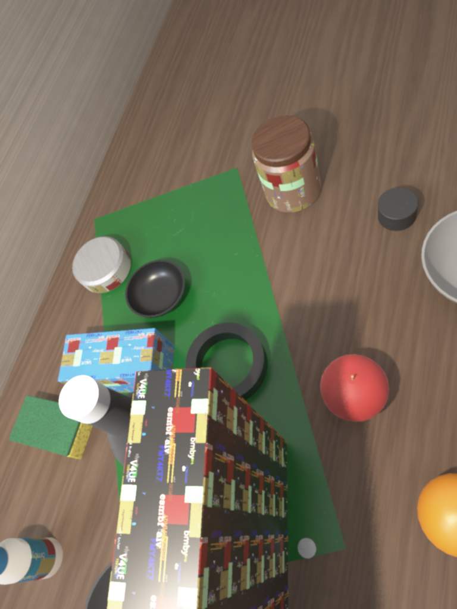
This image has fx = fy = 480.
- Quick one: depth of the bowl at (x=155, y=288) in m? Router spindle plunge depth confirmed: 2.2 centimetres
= 0.715
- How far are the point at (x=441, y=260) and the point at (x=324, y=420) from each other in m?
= 0.249
